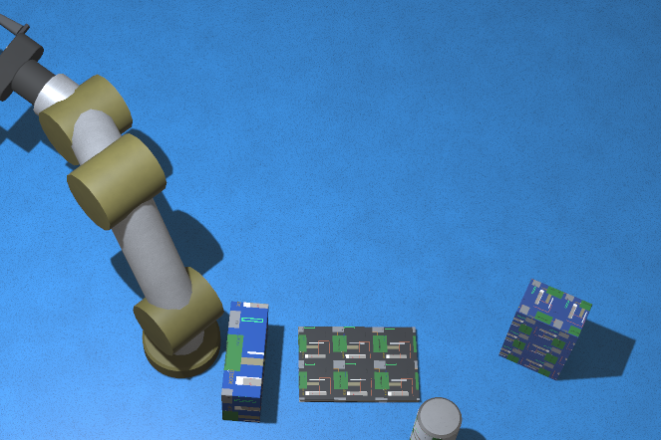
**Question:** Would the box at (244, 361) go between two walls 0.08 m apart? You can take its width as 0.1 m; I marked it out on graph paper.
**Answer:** No

